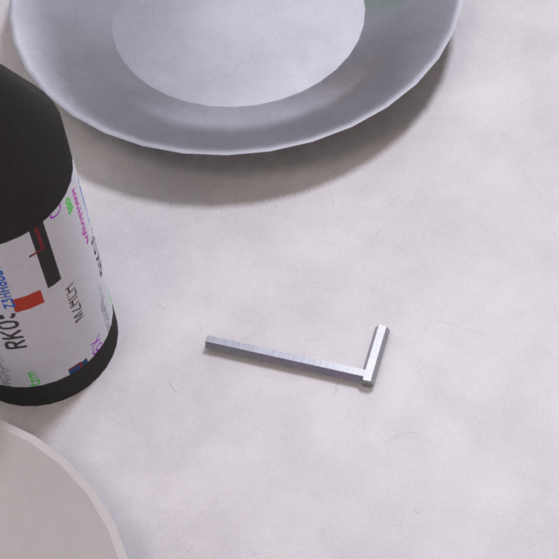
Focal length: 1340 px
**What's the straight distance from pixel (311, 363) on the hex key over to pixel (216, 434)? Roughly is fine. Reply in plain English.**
Straight-line distance, pixel (311, 363) on the hex key to pixel (216, 434): 0.05 metres.

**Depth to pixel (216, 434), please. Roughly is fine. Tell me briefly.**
The distance from the camera to pixel (216, 434) is 0.52 metres.

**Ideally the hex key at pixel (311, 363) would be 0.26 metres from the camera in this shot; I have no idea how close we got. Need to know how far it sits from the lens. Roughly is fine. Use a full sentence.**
The range from the camera to the hex key at pixel (311, 363) is 0.53 metres.

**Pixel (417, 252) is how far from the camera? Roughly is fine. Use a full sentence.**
Relative to the camera, pixel (417, 252) sits at a depth of 0.57 metres.

